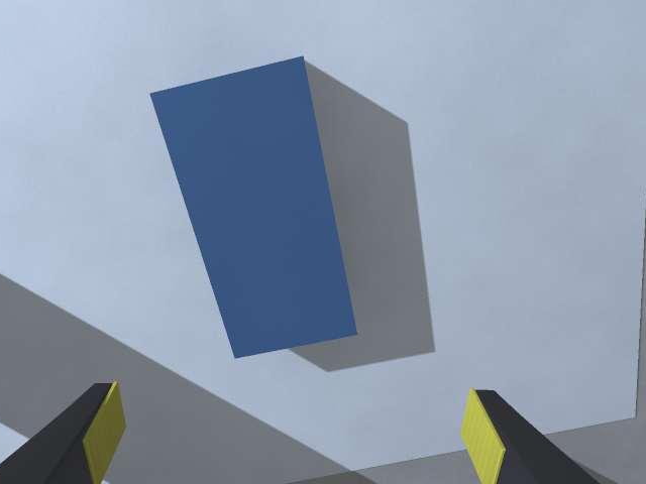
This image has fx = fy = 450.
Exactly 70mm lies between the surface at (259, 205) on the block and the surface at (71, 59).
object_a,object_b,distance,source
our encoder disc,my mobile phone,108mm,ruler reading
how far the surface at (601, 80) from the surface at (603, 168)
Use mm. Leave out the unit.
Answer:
28
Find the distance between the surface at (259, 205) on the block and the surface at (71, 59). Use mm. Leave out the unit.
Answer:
70
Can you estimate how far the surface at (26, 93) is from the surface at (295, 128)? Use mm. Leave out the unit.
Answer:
83
